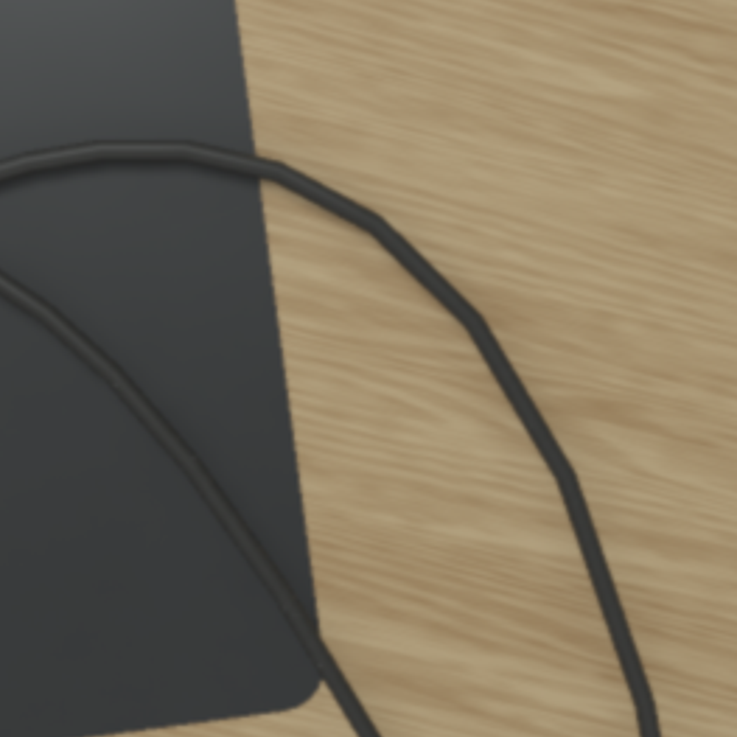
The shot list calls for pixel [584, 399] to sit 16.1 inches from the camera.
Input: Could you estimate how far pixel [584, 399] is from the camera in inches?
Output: 14.4 inches
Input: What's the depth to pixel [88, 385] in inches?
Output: 14.1 inches
